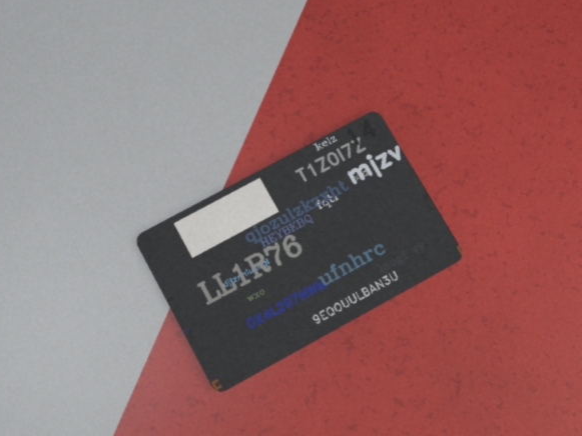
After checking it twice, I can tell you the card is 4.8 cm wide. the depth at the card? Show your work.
True size ≈ 4.8 cm (from the question)
Endpoints: (257, 171), (341, 326)
Apparent size = √((341 − 257)² + (326 − 171)²) = 176 px
Focal length ≈ 990 px
Distance = focal length × true size ÷ apparent size = 990 × 4.8 ÷ 176 = 27.0 cm
